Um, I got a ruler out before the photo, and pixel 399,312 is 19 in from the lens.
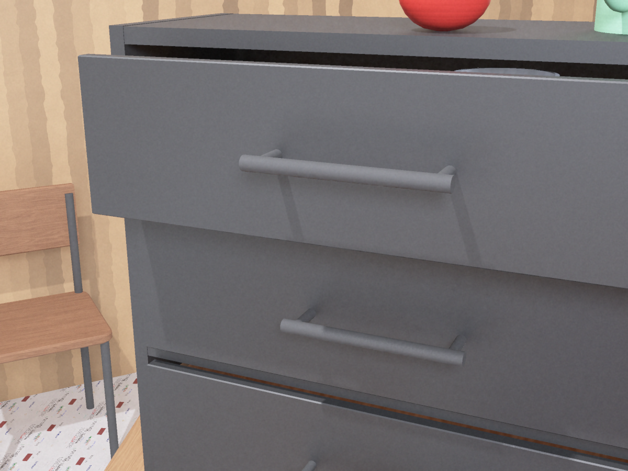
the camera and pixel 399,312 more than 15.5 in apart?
yep

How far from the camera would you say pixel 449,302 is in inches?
18.4 in

